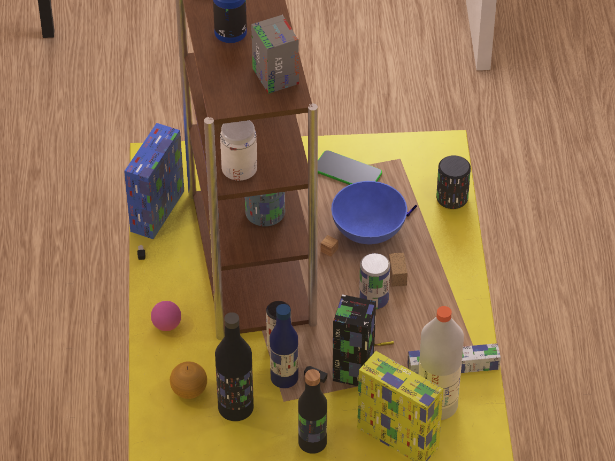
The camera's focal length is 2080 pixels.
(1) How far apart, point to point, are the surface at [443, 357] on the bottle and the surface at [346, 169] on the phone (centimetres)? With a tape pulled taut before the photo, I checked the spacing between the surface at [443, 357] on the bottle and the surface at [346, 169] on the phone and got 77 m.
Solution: That 77 m doesn't fit this picture. I'd estimate 77 cm.
